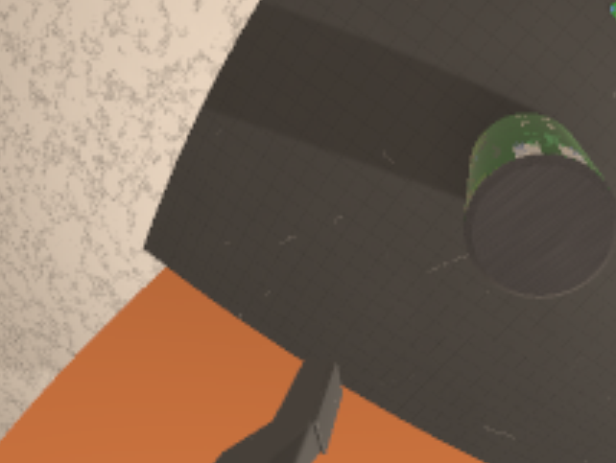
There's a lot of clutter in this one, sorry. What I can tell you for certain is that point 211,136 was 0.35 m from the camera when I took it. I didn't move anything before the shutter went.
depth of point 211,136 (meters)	0.35
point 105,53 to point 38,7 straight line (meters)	0.31
